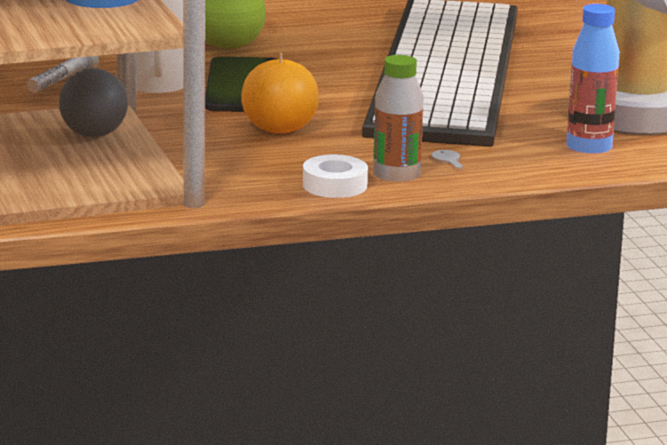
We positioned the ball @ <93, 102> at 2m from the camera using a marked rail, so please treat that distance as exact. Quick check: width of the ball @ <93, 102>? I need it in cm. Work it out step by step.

Distance from the camera = 200.0 cm (given)
Edge pixels: (59, 103), (127, 103)
Size in pixels = 127 - 59 = 68 px
Focal length ≈ 2050 px
Actual size = distance from the camera · size in pixels / focal length = 200.0 · 68 / 2050 = 6.6 cm
